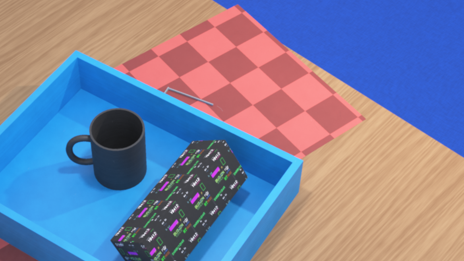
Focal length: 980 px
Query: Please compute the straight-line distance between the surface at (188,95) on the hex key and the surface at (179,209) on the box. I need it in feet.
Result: 1 ft.
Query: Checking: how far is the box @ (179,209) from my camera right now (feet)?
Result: 4.3 ft.
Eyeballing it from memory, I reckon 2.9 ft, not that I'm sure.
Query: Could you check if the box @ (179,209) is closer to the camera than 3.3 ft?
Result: Nope.
